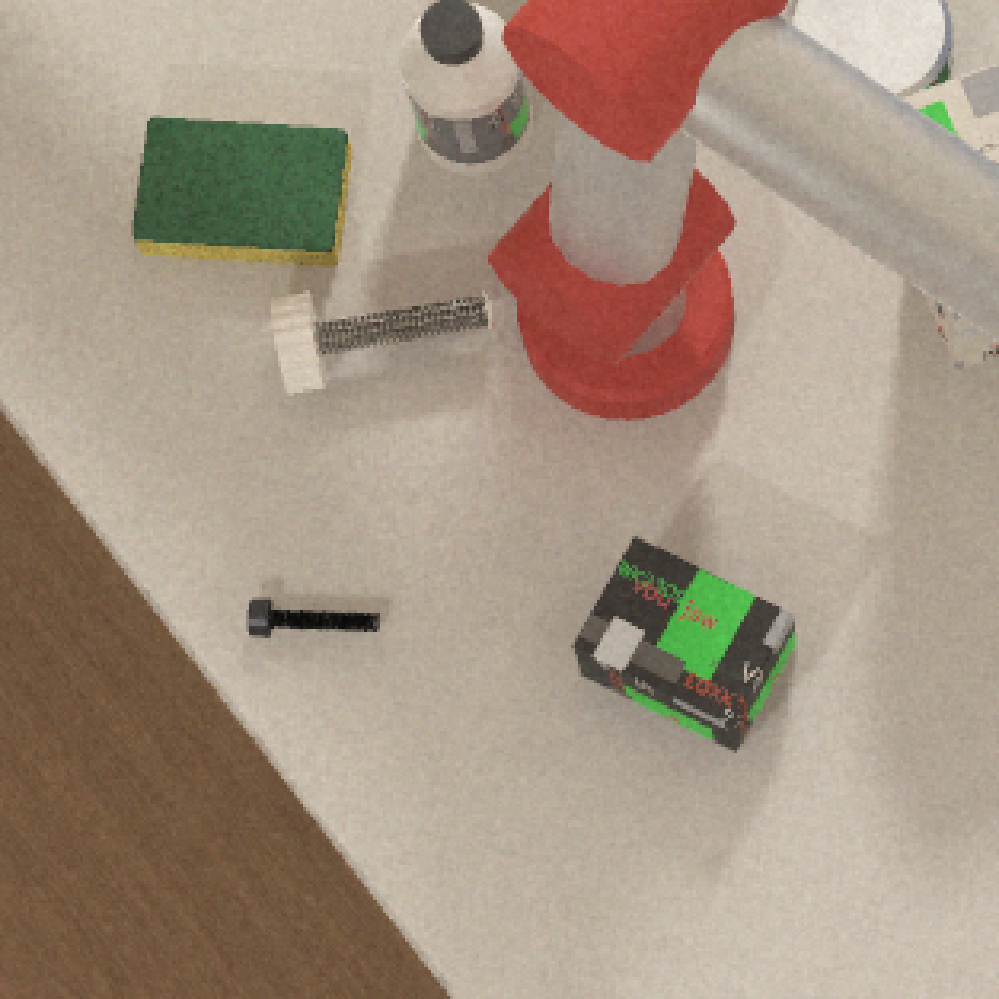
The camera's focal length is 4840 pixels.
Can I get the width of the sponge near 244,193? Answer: 0.07 metres
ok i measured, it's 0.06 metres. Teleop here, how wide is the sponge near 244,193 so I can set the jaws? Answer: 0.06 metres
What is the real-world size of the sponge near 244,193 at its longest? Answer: 0.09 metres
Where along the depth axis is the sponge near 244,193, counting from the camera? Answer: 2.04 metres
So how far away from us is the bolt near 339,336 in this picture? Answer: 2.01 metres
